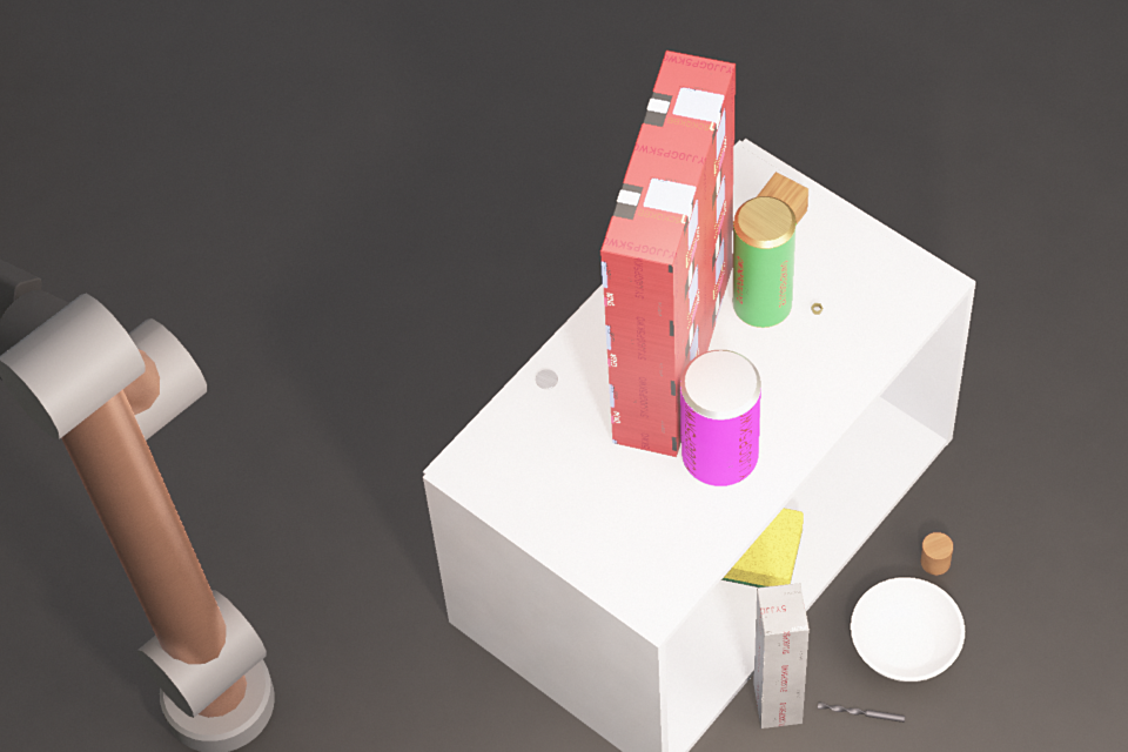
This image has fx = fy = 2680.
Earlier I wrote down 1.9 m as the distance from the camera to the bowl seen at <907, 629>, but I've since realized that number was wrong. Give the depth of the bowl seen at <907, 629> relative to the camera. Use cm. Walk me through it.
True size ≈ 9.9 cm
Edge pixels: (869, 591), (947, 668)
Apparent size = sqrt((947 - 869)^2 + (668 - 591)^2) = 110 px
Depth = focal length * true size / apparent size = 2680 * 9.9 / 110 = 241.2 cm
